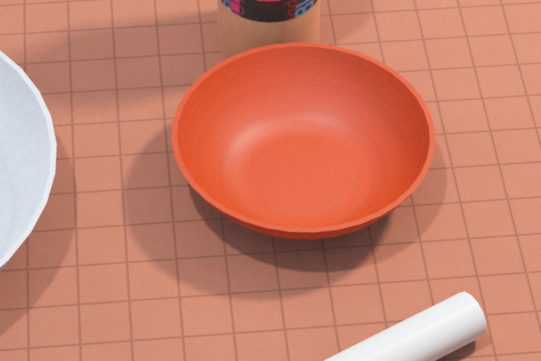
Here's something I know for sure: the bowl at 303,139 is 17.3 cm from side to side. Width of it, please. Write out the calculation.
Physical span ≈ 17.3 cm (given)
There's nothing to calculate: the width is 17.3 cm.
